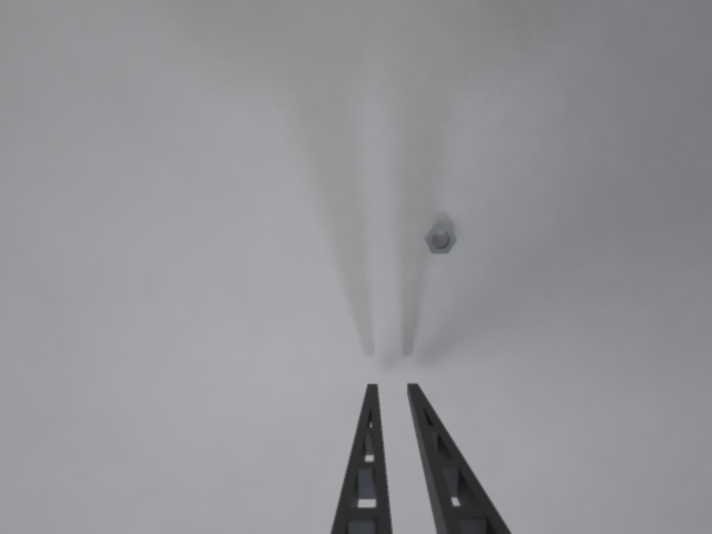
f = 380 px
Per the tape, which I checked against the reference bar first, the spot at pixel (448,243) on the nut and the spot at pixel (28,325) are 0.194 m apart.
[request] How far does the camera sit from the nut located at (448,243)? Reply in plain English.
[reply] The nut located at (448,243) has a depth from the camera of 0.16 m.
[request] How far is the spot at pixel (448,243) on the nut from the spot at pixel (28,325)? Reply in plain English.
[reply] Taking depth into account, the spot at pixel (448,243) on the nut and the spot at pixel (28,325) are 0.194 m apart.
